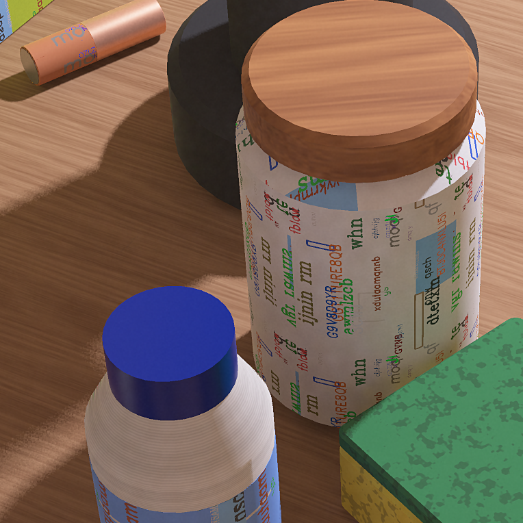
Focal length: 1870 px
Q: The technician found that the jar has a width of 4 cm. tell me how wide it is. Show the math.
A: Real span = 4.0 cm (given)
Answer: 4.0 cm
